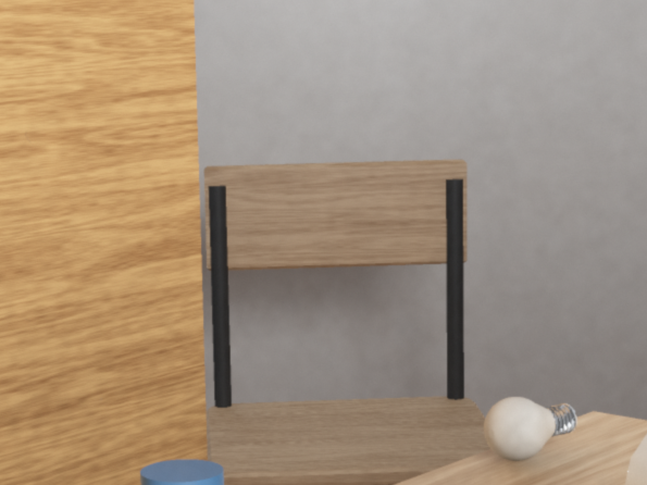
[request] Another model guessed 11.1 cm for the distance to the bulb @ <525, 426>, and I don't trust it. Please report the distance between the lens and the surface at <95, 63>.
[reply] About 122 cm
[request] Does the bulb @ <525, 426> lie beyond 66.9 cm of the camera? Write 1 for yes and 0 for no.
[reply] 1
